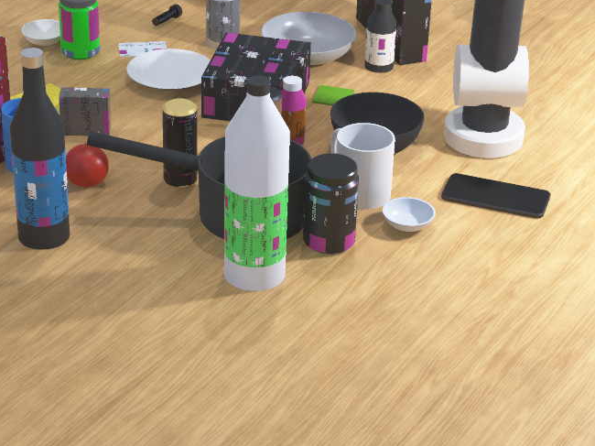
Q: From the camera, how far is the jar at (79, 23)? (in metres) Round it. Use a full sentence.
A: In camera coordinates, the jar at (79, 23) has a depth of 2.8 metres.
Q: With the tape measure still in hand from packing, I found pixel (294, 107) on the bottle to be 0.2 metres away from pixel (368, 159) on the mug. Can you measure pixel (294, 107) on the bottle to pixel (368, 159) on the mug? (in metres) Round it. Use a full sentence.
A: The 3D distance between pixel (294, 107) on the bottle and pixel (368, 159) on the mug comes to 0.2 metres.
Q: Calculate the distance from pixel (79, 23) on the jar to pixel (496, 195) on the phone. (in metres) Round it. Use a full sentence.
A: Between pixel (79, 23) on the jar and pixel (496, 195) on the phone, the distance is 0.8 metres.
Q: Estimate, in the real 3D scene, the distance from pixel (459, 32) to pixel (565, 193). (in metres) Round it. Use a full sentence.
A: A string stretched from pixel (459, 32) to pixel (565, 193) would measure 0.5 metres.
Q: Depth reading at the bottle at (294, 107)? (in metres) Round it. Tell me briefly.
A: The bottle at (294, 107) sits 2.4 metres from the camera.
